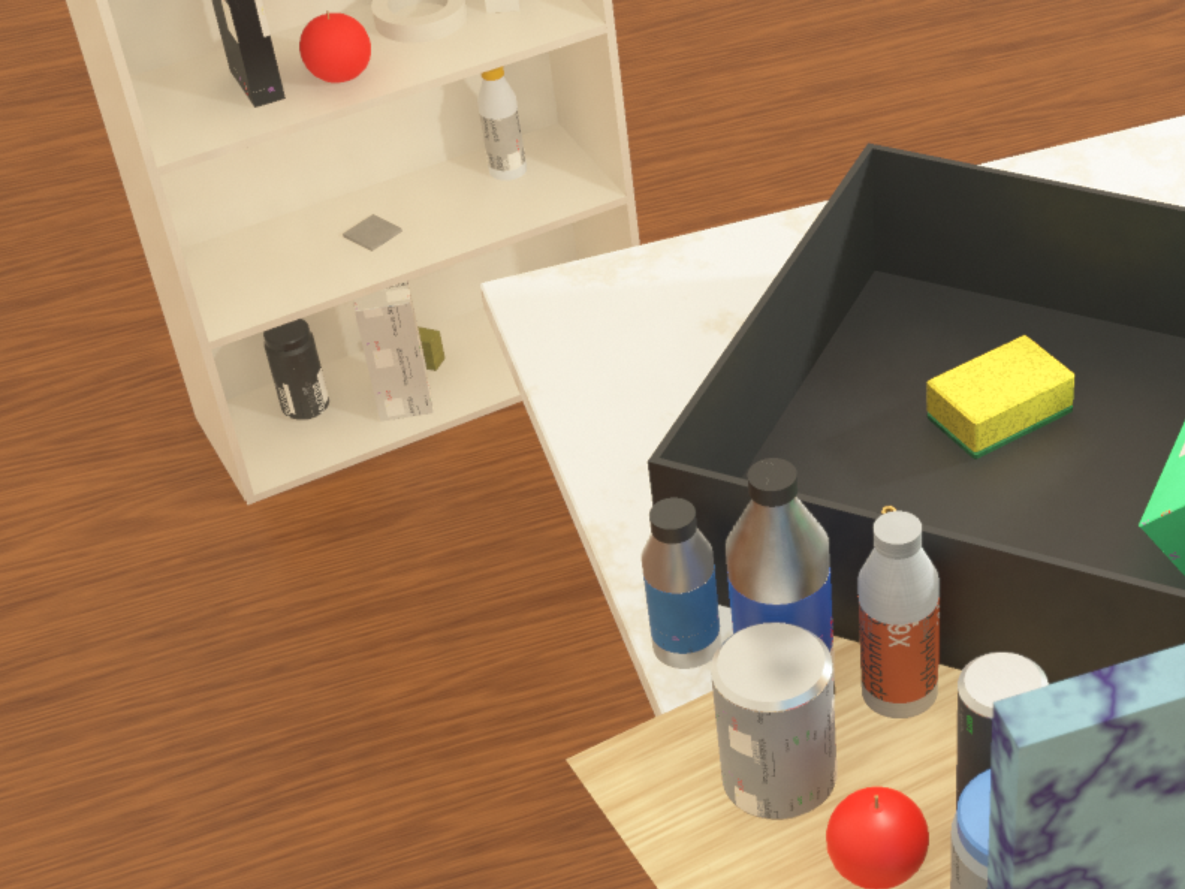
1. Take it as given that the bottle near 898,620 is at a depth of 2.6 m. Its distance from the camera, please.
2.6 m
